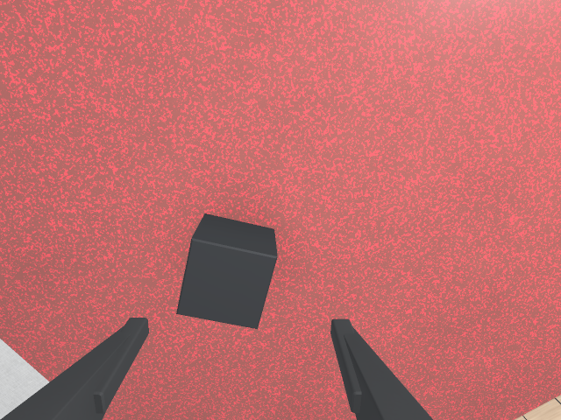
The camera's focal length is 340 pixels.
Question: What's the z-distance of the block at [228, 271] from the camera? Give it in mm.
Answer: approximately 218 mm

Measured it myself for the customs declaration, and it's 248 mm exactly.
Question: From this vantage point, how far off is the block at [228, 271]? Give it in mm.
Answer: 248 mm

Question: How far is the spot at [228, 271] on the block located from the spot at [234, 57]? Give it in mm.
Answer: approximately 163 mm

